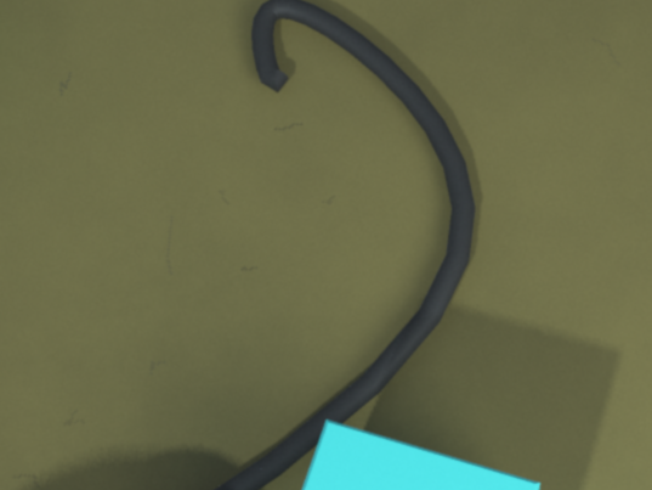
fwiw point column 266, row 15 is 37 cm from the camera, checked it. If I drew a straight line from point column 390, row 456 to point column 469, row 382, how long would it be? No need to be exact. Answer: 5 cm.
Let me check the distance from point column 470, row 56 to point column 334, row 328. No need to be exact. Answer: 7 cm.
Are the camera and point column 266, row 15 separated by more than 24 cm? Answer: Yes.
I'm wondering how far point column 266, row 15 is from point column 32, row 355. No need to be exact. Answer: 9 cm.
